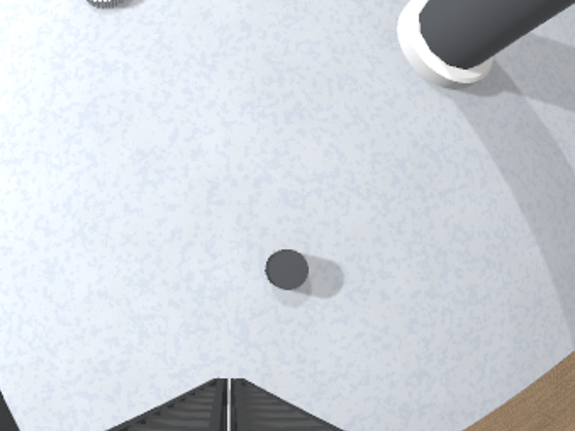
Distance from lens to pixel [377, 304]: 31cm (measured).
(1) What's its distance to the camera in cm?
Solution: 31cm.
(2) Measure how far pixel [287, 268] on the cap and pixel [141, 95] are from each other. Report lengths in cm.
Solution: 15.6cm.
